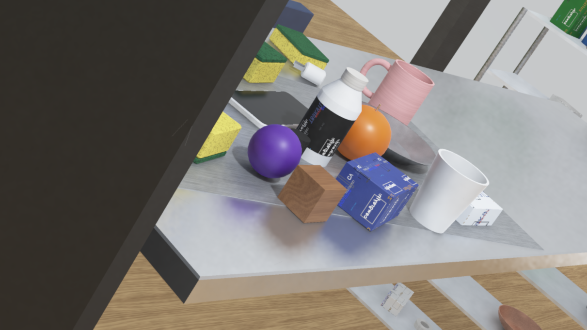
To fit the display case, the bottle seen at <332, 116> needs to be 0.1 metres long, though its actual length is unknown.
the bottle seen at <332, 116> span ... 0.12 metres
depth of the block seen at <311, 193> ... 0.98 metres
